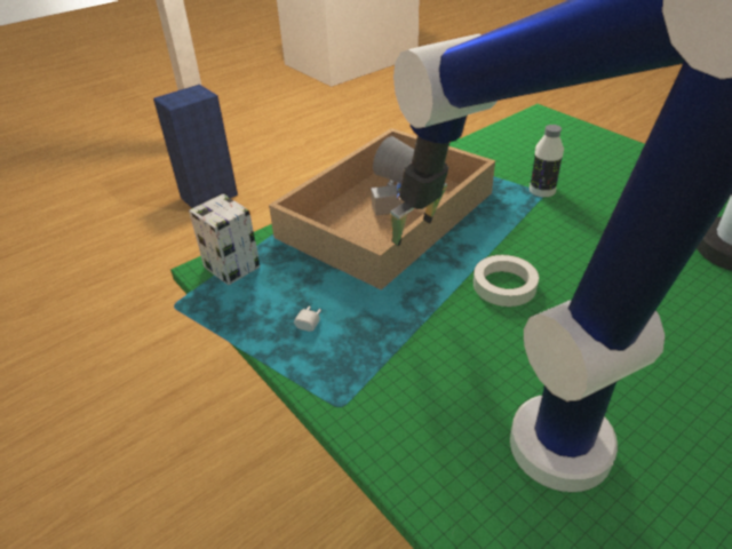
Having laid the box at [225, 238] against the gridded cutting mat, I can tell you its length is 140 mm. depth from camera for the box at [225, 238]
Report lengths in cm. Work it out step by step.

Real size ≈ 14.0 cm (given)
Edges: (215, 198), (237, 279)
Apparent size = √((237 - 215)² + (279 - 198)²) = 84 px
Focal length ≈ 600 px
Depth = focal length × real size / apparent size = 600 × 14.0 / 84 = 100.0 cm
